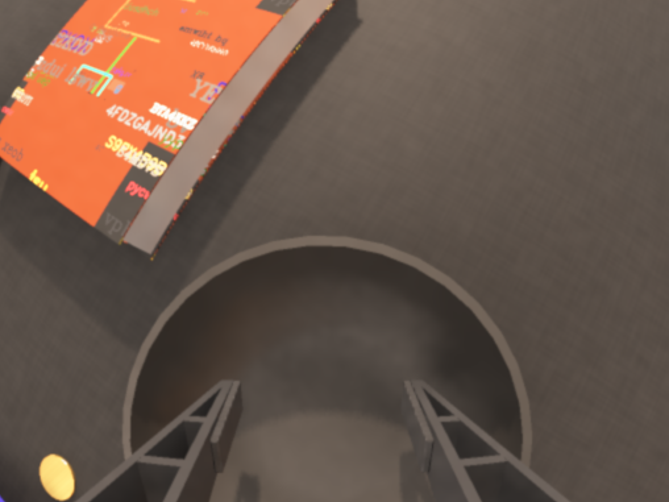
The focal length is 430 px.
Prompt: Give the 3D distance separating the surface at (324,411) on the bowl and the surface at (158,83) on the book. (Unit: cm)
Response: 14.8

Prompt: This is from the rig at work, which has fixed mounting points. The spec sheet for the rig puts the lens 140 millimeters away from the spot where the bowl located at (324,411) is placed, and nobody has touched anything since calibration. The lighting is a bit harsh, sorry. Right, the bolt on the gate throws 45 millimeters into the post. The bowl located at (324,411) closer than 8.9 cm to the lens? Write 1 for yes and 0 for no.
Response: 0

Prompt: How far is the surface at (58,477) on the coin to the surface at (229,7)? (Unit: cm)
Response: 21.7

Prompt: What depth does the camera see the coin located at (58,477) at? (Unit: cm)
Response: 14.2

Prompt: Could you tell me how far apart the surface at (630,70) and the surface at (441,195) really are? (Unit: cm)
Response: 12.8

